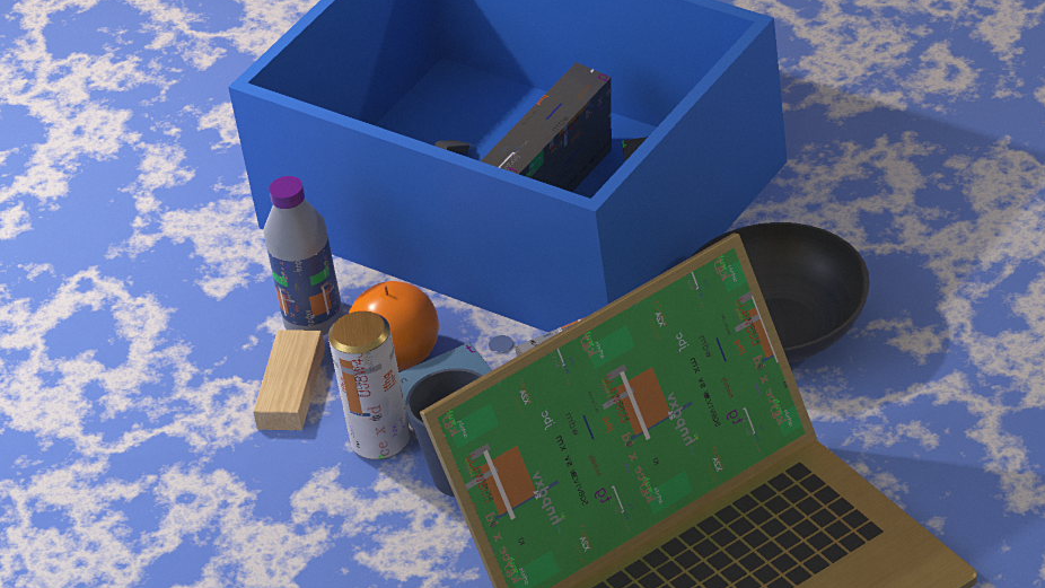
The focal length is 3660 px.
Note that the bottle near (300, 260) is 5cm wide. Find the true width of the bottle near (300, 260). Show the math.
True span = 5.0 cm (as stated)
No estimate is needed, so the answer is 5.0 cm.
